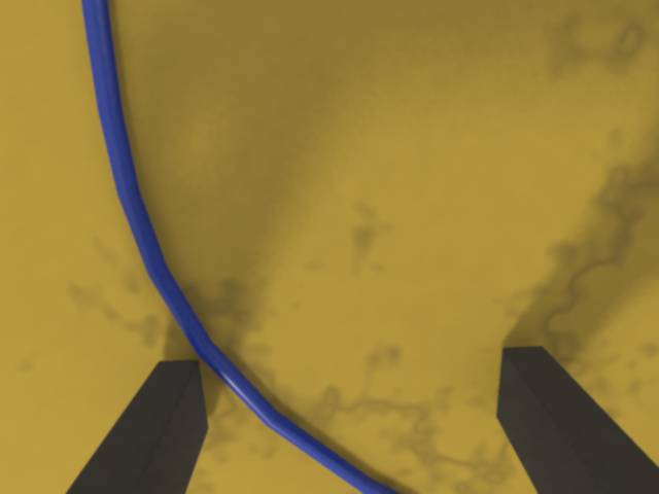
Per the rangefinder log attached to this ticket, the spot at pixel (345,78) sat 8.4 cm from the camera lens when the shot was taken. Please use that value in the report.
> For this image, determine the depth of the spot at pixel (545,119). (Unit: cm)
8.7 cm
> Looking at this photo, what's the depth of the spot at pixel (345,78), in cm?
8.4 cm
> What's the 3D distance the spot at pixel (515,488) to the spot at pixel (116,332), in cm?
10.8 cm
